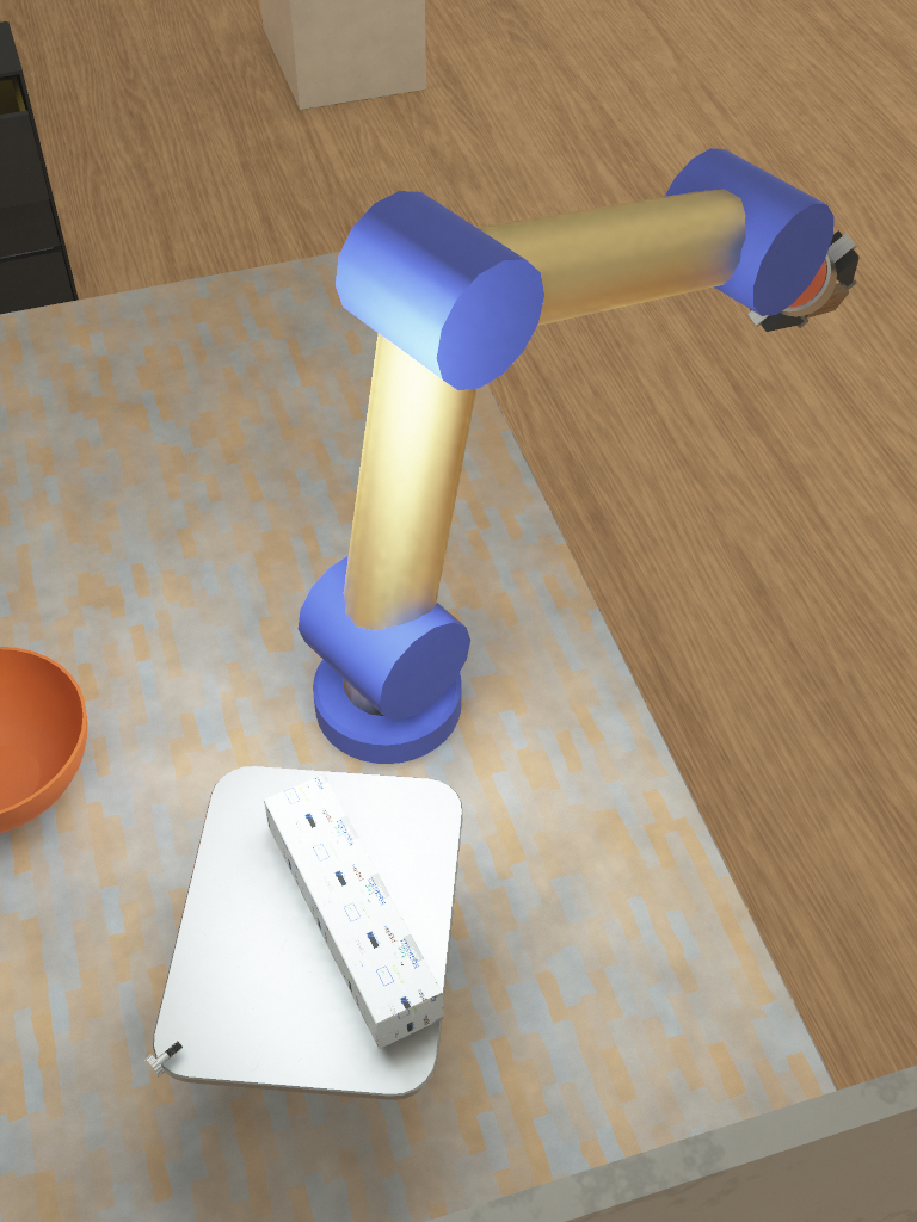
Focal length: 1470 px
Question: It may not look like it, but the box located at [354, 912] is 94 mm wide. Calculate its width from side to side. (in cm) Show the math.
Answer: Physical span = 9.4 cm (given)
No estimate is needed, so the answer is 9.4 cm.
